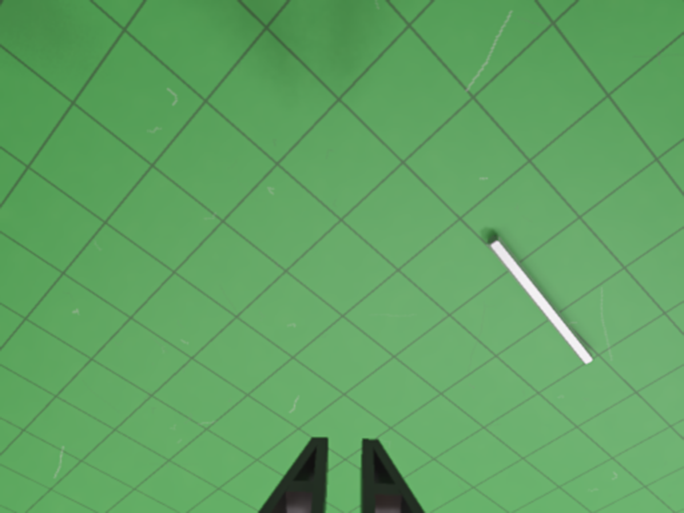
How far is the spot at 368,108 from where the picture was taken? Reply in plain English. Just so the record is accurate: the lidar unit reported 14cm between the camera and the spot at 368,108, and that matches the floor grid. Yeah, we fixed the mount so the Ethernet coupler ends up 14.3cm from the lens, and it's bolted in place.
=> The spot at 368,108 sits 14cm from the camera.
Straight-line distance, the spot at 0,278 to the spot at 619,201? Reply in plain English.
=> Between the spot at 0,278 and the spot at 619,201, the distance is 19.3cm.
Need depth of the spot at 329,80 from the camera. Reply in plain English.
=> In camera coordinates, the spot at 329,80 has a depth of 13.6cm.
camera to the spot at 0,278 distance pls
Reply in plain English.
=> The spot at 0,278 sits 16.8cm from the camera.
